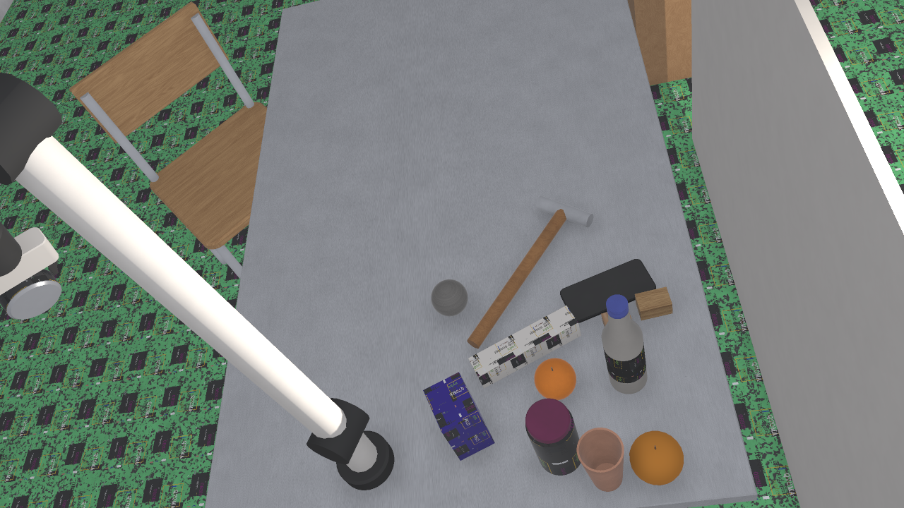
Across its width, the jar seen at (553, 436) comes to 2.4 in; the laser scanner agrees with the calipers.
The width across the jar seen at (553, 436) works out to 2.4 in.
